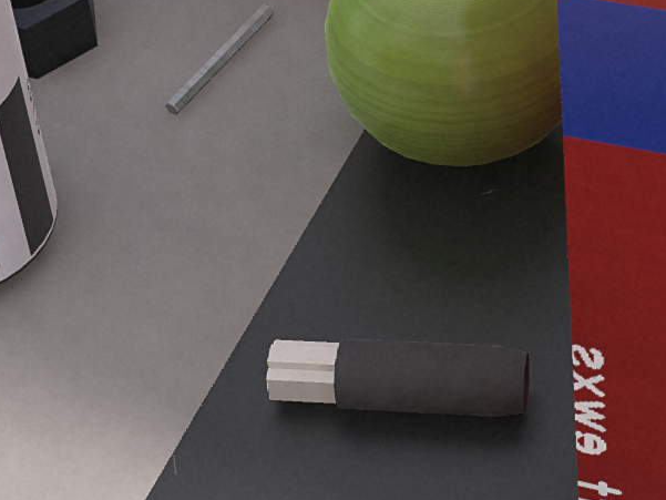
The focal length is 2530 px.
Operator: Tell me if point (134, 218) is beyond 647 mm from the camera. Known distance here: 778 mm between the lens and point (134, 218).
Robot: Yes.
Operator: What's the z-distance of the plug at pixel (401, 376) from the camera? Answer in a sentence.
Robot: The plug at pixel (401, 376) sits 702 mm from the camera.
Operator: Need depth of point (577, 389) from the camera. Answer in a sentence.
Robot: The distance between the lens and point (577, 389) is 608 mm.
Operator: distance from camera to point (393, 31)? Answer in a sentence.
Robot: The camera sees point (393, 31) at a depth of 732 mm.
